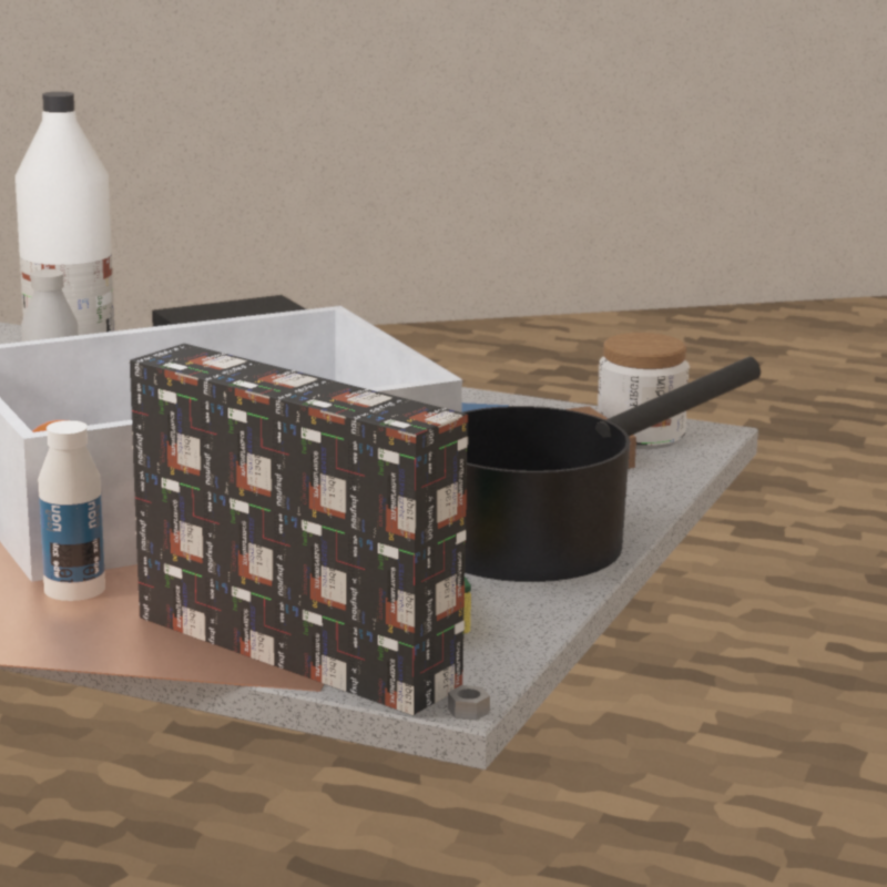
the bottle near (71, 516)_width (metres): 0.05
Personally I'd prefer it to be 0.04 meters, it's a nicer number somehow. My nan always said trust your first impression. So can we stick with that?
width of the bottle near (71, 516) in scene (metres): 0.05
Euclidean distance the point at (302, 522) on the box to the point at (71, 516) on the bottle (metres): 0.23
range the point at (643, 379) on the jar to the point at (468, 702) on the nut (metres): 0.6
